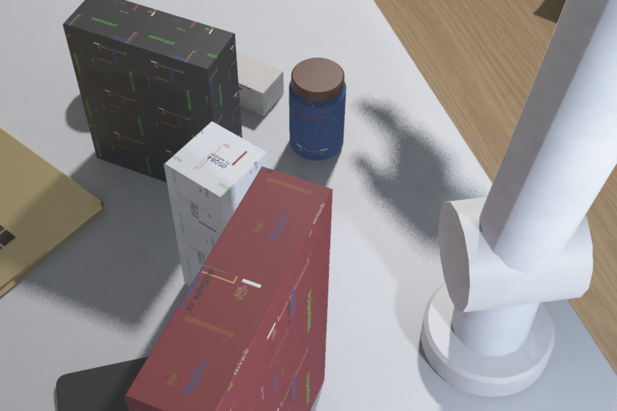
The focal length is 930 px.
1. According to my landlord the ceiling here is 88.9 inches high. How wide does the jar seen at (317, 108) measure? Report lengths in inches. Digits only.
2.5
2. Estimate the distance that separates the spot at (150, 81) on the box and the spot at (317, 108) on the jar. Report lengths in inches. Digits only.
7.5
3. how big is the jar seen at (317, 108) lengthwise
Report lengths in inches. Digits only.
4.8
